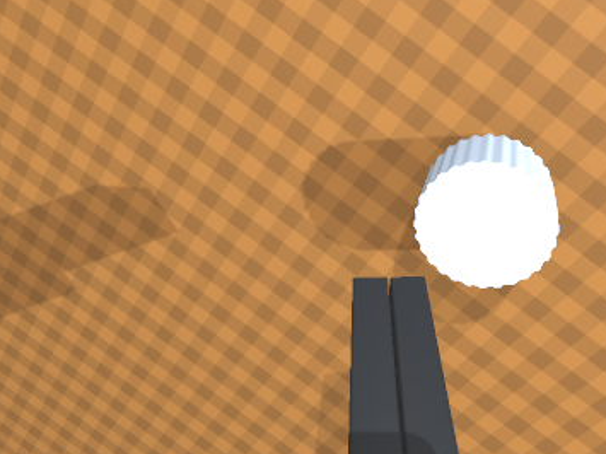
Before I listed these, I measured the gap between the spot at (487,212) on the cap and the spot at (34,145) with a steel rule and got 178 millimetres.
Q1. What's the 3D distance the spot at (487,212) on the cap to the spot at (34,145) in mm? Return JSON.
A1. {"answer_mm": 178}

